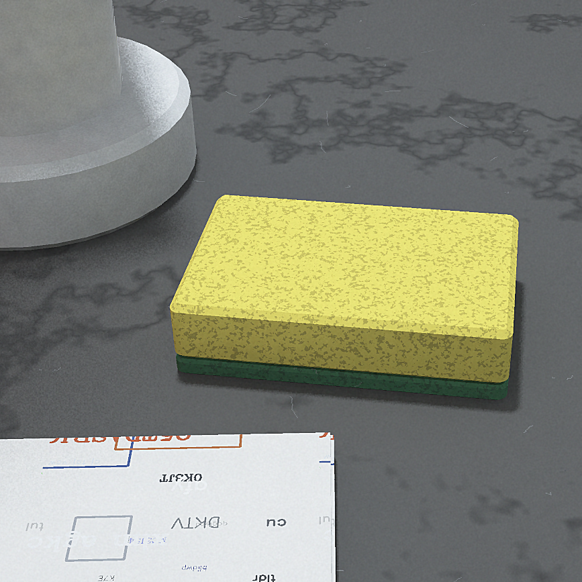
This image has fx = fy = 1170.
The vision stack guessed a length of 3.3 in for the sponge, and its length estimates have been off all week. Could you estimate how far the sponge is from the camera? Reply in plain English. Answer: The distance from the camera to the sponge is 14.1 in.
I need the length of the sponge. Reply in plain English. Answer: Along its longest axis, the sponge measures 4.1 in.
